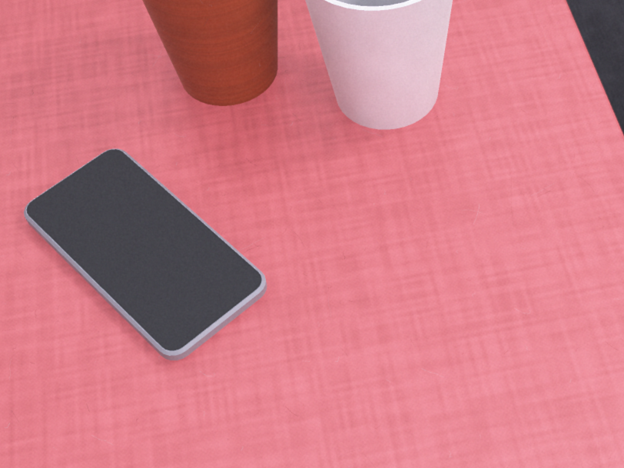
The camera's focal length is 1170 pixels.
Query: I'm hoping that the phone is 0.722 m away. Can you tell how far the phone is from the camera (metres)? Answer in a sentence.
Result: In camera coordinates, the phone has a depth of 0.645 m.
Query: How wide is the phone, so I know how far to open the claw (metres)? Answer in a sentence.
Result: For the phone, the width is 0.07 m.
